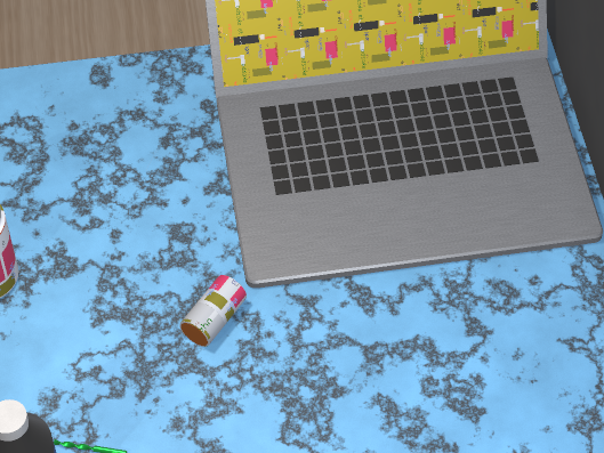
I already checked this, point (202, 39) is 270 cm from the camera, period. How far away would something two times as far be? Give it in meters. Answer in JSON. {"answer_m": 5.4}
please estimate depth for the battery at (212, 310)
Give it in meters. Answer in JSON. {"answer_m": 1.54}
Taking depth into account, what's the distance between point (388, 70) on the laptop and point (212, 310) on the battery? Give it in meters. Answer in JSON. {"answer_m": 0.35}
